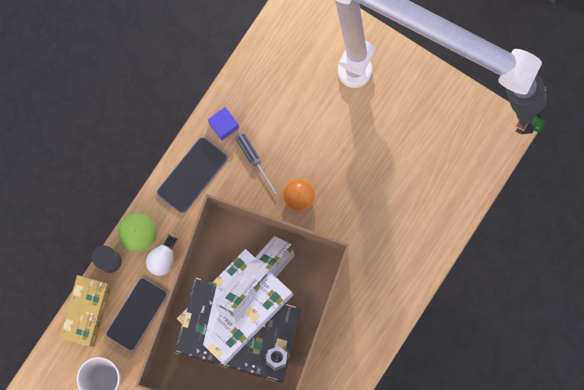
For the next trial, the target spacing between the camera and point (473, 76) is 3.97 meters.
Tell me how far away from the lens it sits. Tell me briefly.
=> The distance from the camera to point (473, 76) is 3.39 meters.
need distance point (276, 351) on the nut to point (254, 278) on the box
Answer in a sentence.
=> The 3D distance between point (276, 351) on the nut and point (254, 278) on the box comes to 0.15 meters.
